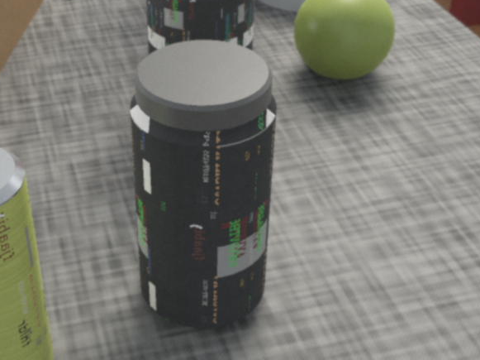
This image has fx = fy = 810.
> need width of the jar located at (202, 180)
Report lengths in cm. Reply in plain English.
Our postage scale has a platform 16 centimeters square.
Probably around 7.1 centimeters.
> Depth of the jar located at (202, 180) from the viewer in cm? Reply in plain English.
Its depth is about 39.7 centimeters.
